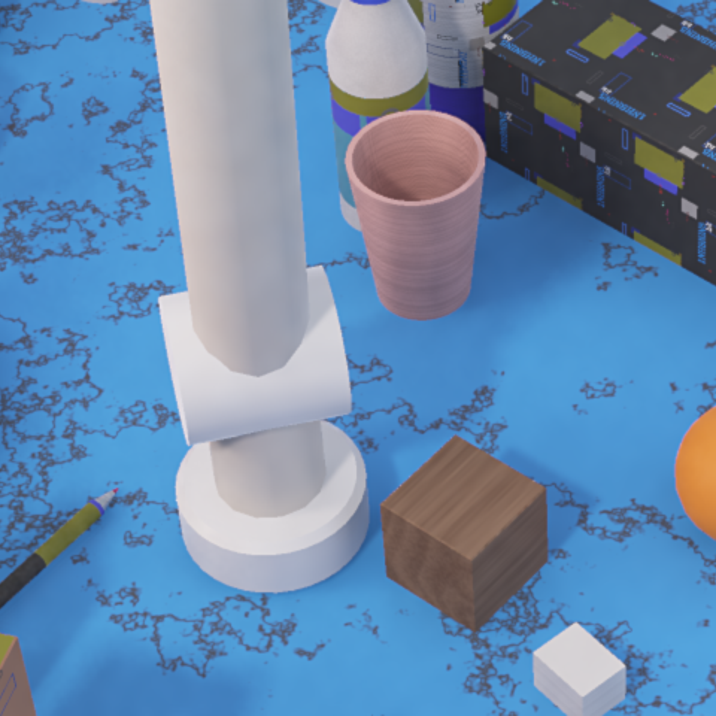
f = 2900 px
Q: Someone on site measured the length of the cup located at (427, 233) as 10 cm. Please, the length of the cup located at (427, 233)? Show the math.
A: Actual size ≈ 10.0 cm (your figure)
No estimate is needed, so the answer is 10.0 cm.
